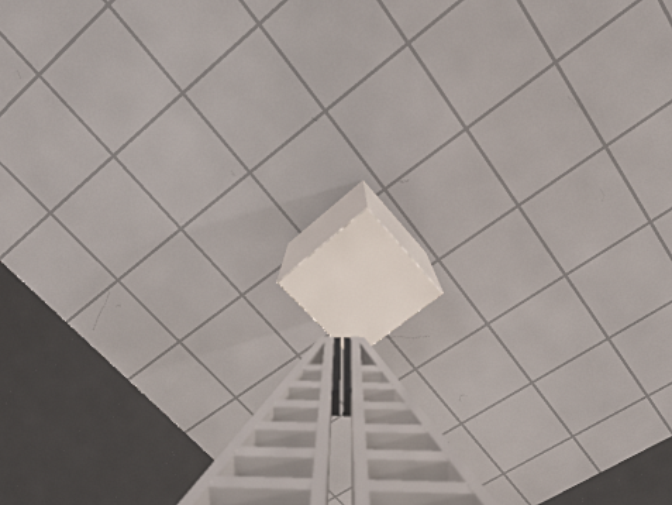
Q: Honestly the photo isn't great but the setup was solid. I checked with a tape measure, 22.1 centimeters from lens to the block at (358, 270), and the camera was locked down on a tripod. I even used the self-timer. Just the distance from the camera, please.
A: 22.1 centimeters
